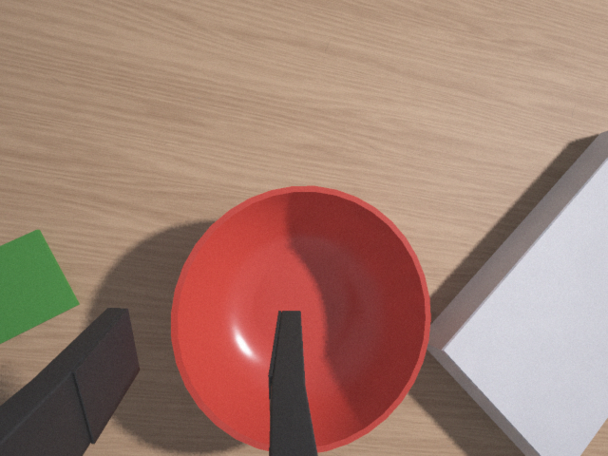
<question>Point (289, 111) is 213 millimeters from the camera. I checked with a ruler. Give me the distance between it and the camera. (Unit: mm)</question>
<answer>213 millimeters.</answer>
